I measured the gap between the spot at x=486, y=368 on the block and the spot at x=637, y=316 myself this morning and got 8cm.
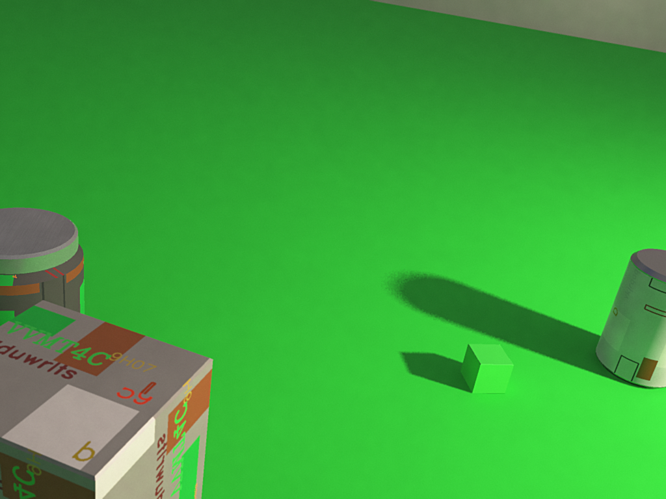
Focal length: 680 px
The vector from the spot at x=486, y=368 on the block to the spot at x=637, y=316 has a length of 8cm.
